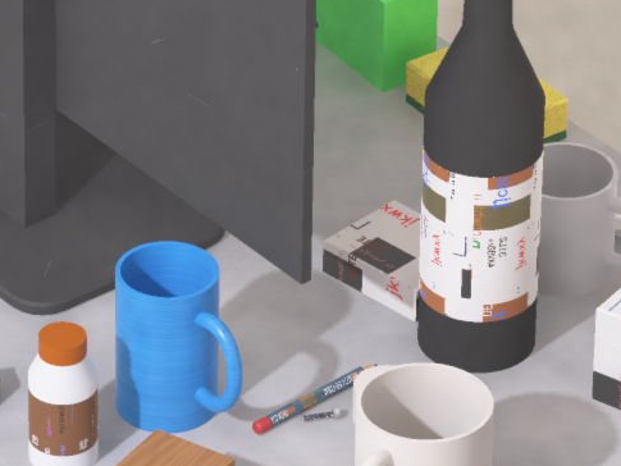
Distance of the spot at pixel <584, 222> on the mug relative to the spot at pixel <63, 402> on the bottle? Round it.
0.4 m

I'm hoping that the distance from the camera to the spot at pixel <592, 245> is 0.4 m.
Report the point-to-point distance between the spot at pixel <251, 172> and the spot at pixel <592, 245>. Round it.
0.3 m

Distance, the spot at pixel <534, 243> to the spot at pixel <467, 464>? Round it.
0.2 m

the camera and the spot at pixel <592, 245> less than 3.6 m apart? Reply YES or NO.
NO

